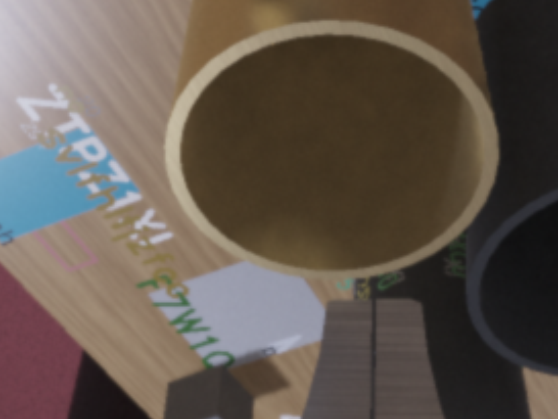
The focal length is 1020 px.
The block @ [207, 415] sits 0.414 metres from the camera.
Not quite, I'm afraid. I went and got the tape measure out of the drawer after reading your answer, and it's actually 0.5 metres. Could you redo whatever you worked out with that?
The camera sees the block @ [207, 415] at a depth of 0.5 metres.
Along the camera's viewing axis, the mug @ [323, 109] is 0.344 metres out.
